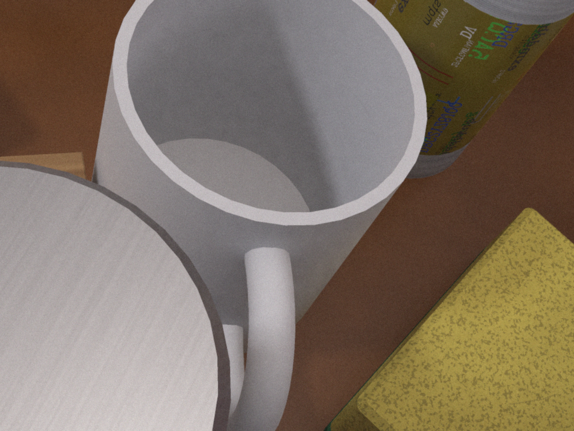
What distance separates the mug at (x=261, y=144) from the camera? 29 cm
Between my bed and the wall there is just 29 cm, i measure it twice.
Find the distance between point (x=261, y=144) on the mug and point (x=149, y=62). 6 cm
